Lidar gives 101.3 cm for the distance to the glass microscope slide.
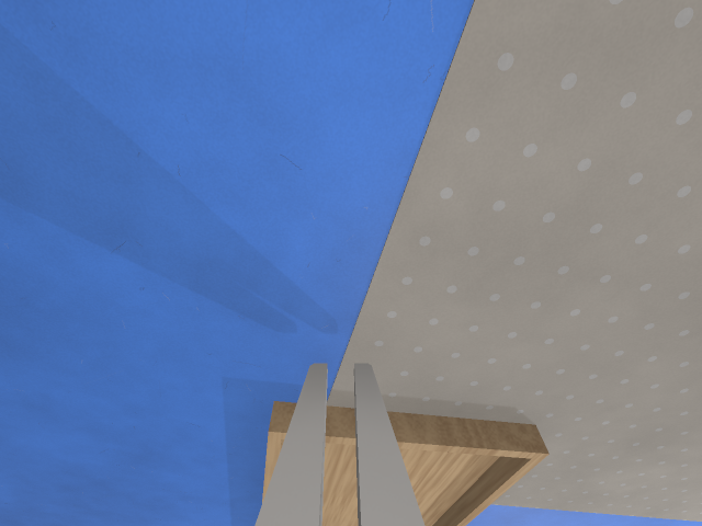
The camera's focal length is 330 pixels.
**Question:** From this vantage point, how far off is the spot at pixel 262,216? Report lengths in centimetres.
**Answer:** approx. 10.6 centimetres

